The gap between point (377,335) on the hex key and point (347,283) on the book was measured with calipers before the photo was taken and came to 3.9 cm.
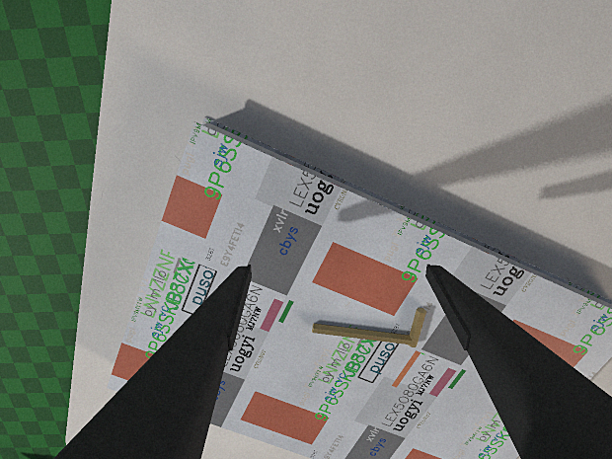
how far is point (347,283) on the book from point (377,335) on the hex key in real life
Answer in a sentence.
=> Between point (377,335) on the hex key and point (347,283) on the book, the distance is 3.9 cm.
